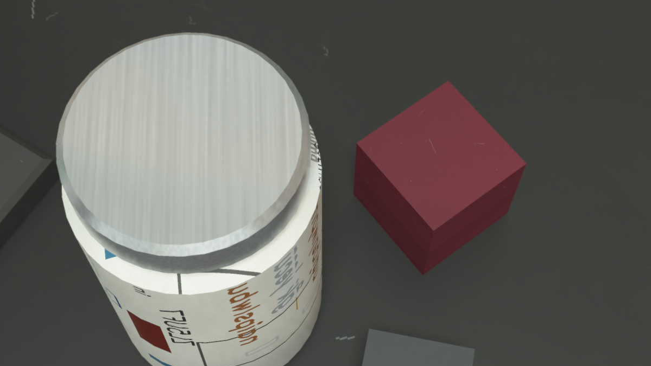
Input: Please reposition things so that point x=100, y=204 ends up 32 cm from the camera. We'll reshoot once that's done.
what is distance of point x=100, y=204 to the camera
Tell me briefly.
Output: Roughly 24.3 cm.
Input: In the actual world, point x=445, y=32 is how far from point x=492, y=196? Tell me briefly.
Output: Looks like 8.8 cm.
